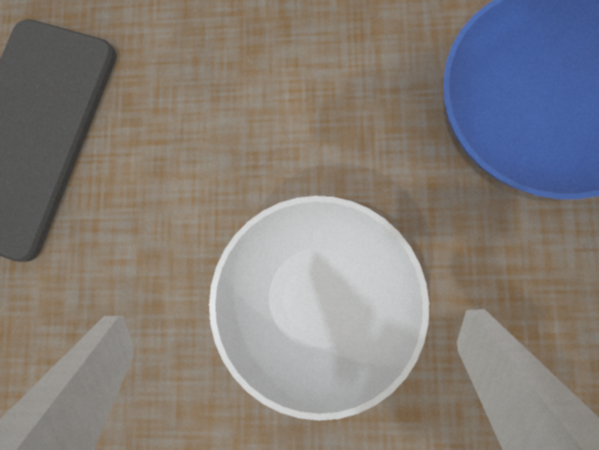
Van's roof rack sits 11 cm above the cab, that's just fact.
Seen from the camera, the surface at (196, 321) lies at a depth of 22 cm.
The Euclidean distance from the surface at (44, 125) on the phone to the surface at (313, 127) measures 18 cm.
